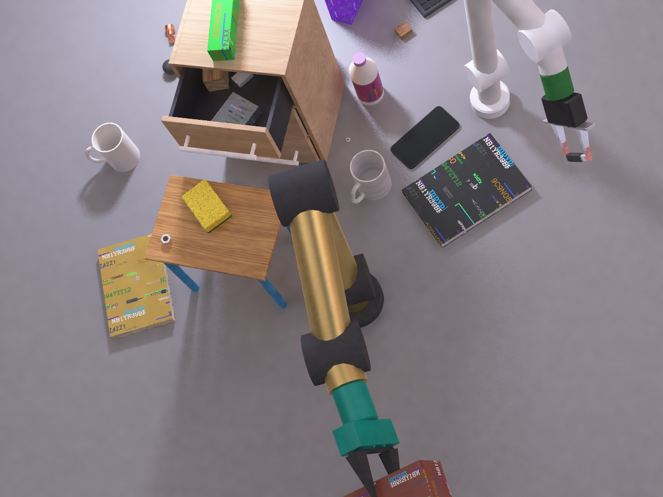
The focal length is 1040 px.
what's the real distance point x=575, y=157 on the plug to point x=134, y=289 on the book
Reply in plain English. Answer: Taking depth into account, point x=575, y=157 on the plug and point x=134, y=289 on the book are 1.05 m apart.
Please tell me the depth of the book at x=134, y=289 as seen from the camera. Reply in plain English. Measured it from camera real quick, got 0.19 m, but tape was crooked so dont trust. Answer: Along the camera's viewing axis, the book at x=134, y=289 is 2.43 m out.
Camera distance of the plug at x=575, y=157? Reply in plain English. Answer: The plug at x=575, y=157 sits 2.09 m from the camera.
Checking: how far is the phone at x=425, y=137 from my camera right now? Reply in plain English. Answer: In camera coordinates, the phone at x=425, y=137 has a depth of 2.44 m.
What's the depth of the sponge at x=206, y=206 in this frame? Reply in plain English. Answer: In camera coordinates, the sponge at x=206, y=206 has a depth of 2.18 m.
